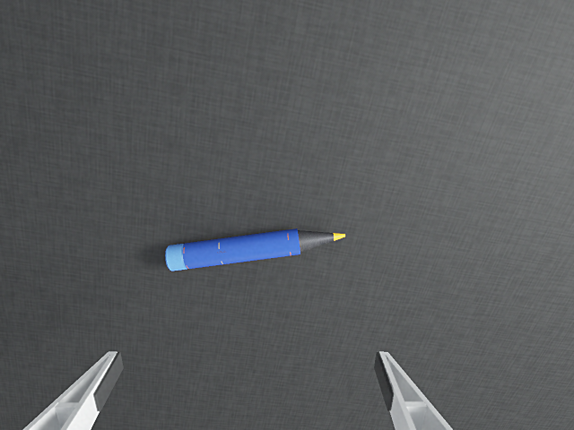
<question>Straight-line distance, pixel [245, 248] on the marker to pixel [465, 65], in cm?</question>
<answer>15.9</answer>
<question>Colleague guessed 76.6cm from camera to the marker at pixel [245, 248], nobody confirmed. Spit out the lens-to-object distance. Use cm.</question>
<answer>21.4</answer>
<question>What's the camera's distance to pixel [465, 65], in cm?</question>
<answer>19.2</answer>
